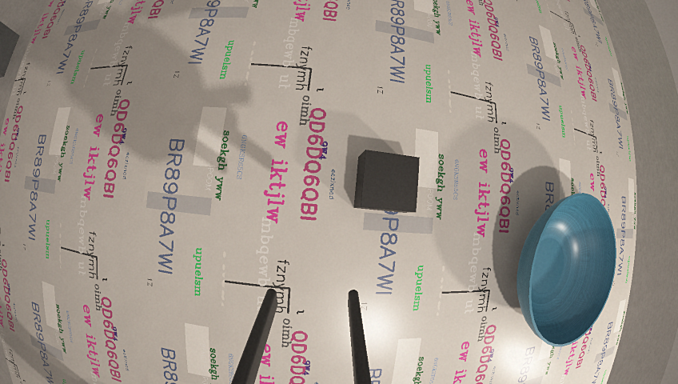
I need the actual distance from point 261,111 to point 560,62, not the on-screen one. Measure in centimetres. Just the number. 42.8
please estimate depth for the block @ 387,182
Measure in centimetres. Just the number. 24.5
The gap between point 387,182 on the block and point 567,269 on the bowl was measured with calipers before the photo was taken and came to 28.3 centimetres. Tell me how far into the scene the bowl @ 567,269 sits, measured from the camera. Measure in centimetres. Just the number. 29.6
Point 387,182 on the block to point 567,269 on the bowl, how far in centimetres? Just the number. 28.3
